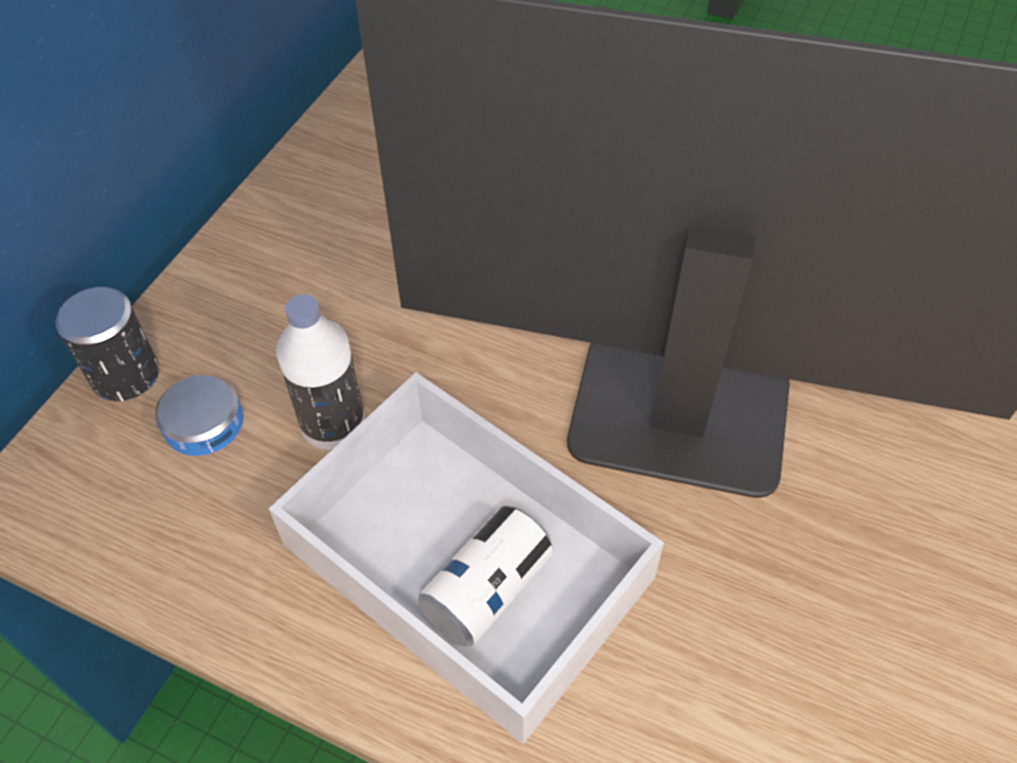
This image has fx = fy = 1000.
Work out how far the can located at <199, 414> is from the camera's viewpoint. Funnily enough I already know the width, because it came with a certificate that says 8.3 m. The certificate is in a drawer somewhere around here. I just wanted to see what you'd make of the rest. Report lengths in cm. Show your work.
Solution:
8.3 m can't be right, so I'll go by the picture.
Real size ≈ 8.3 cm
Edges: (162, 433), (237, 396)
Size in pixels = sqrt((237 - 162)^2 + (433 - 396)^2) = 84 px
Distance from the camera = focal length * real size / size in pixels = 1000 * 8.3 / 84 = 98.8 cm
